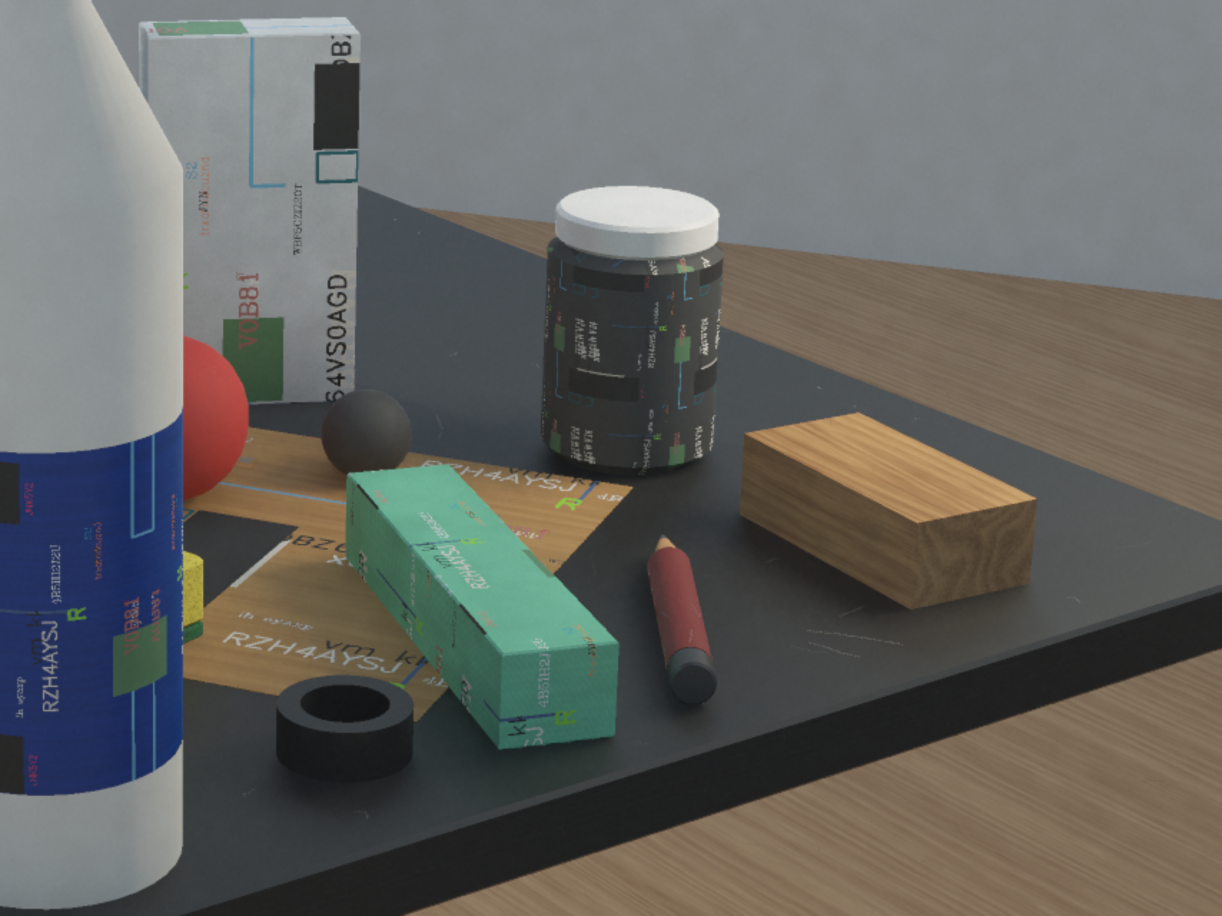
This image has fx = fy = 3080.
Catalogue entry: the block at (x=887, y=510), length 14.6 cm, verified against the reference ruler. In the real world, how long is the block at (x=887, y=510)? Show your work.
True size ≈ 14.6 cm (from the question)
There's nothing to calculate: the length is 14.6 cm.
